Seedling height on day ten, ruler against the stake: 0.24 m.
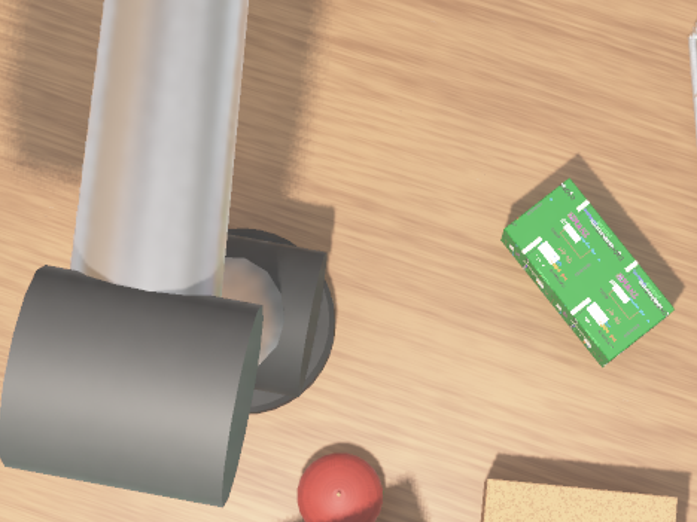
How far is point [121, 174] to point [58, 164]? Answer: 0.61 m
